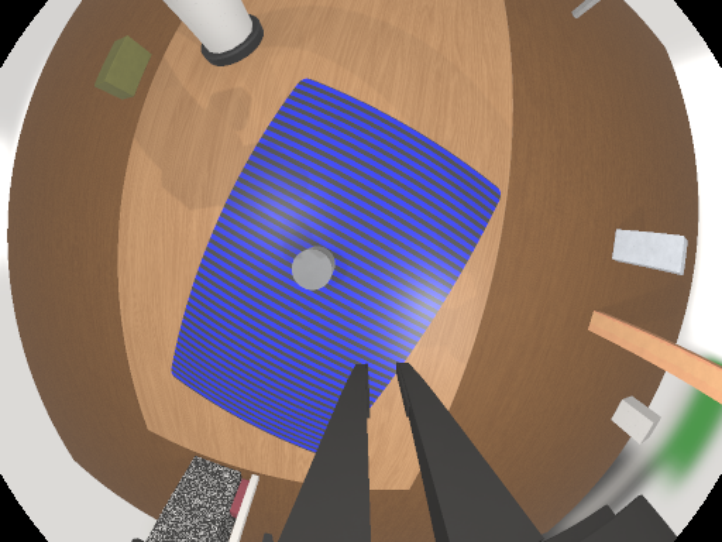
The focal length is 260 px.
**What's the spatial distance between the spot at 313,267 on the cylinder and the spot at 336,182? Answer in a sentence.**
My estimate is 3.9 inches.

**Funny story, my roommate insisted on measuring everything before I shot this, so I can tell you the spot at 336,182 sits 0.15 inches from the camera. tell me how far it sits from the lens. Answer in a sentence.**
Roughly 10.6 inches. The 0.15 inches figure must have the wrong number or unit.

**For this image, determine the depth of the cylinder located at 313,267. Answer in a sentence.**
Its depth is about 9.5 inches.

